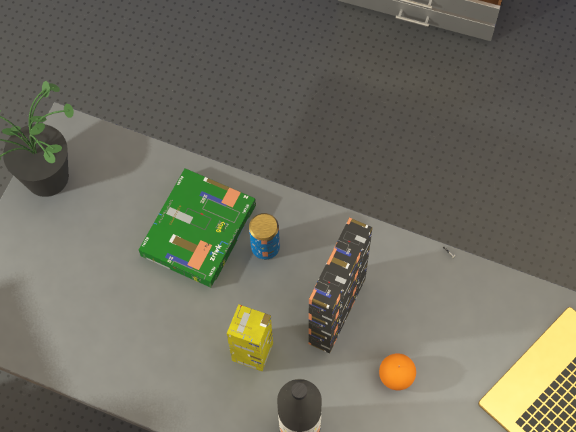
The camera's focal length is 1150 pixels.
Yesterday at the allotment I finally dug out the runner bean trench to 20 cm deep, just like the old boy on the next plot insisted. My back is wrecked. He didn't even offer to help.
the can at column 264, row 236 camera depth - 252 cm.
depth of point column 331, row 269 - 230 cm.
